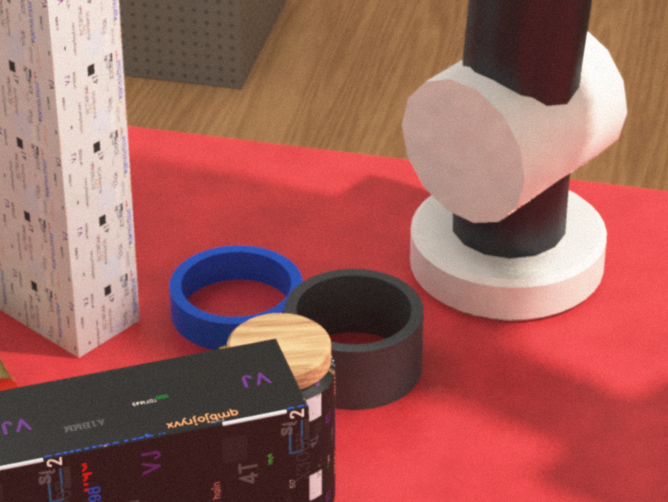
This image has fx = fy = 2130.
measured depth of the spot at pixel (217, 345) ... 1.44m
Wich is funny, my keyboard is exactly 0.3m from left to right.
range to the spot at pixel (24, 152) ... 1.37m
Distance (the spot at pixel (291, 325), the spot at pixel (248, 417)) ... 0.2m
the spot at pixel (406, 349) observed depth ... 1.38m
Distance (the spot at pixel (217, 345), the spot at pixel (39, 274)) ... 0.13m
